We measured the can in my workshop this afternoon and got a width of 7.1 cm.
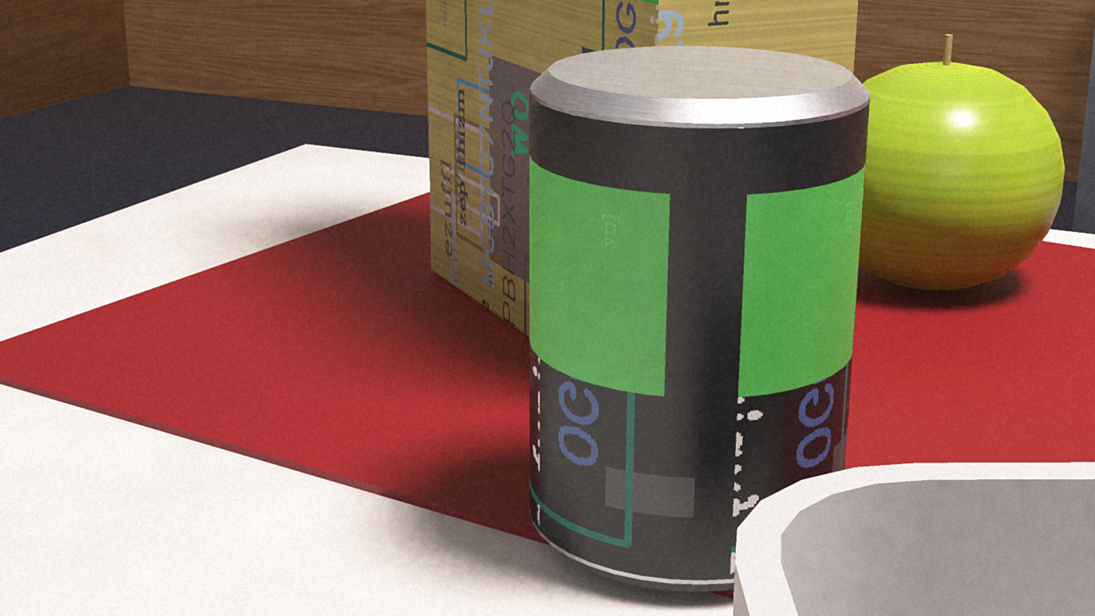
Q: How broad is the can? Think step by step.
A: Actual size ≈ 7.1 cm (from the question)
Answer: 7.1 cm
